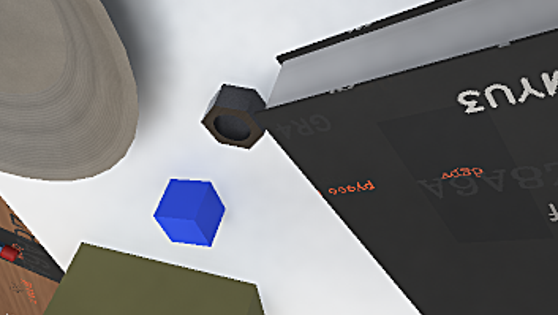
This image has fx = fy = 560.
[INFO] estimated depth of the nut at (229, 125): 19.5 cm
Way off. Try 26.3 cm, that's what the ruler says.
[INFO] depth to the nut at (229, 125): 26.3 cm
